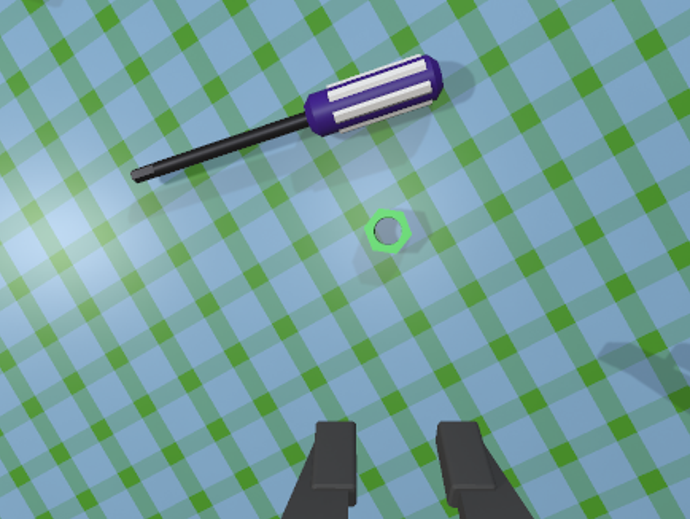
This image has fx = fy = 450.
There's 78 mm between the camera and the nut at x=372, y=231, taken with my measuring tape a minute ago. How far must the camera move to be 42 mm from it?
36 mm.
